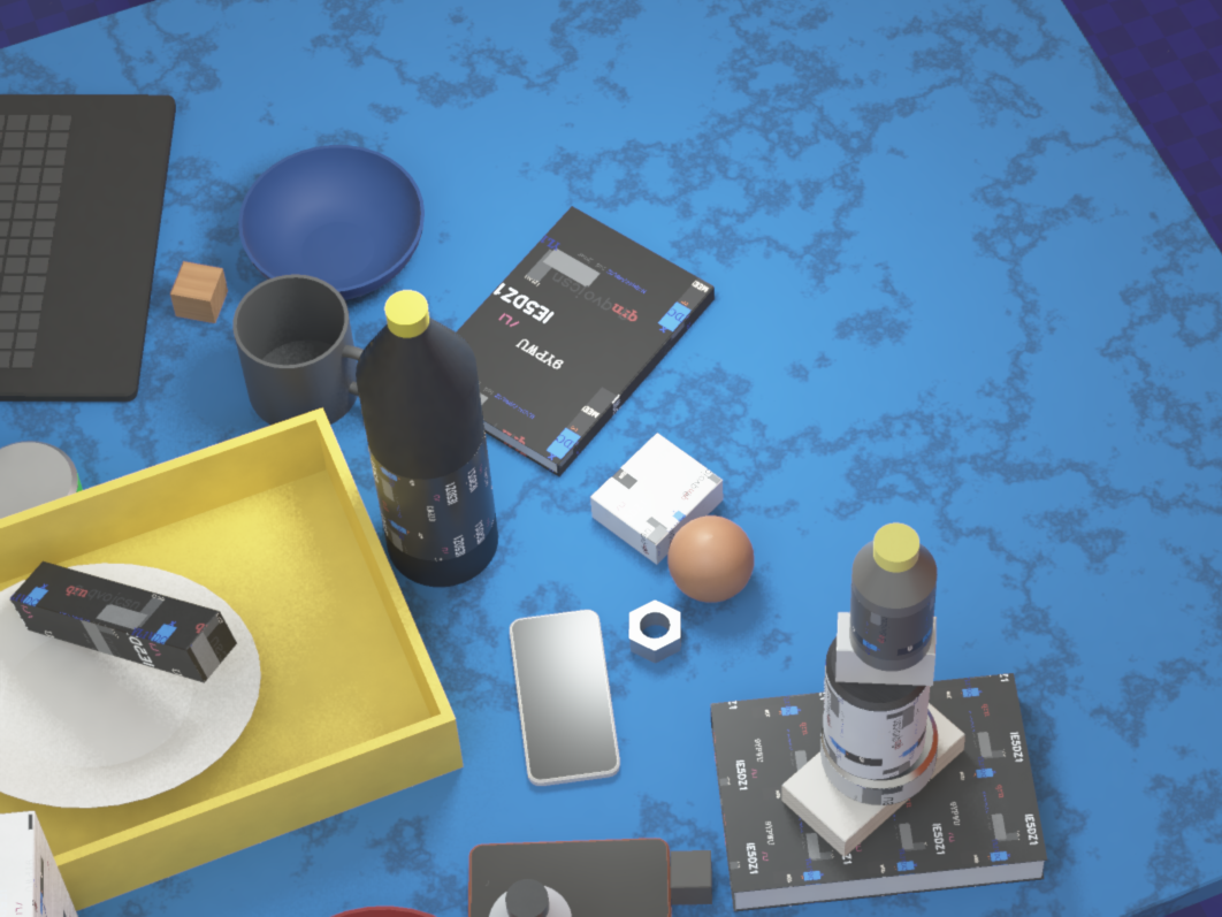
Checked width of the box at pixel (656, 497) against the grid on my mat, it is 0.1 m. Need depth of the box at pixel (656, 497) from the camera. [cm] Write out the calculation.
True size = 10.0 cm (from the question)
Edge pixels: (619, 535), (694, 460)
Size in pixels = sqrt((694 - 619)^2 + (535 - 460)^2) = 106 px
Focal length: about 3250 px
Distance from the camera = focal length * true size / size in pixels = 3250 * 10.0 / 106 = 306.6 cm
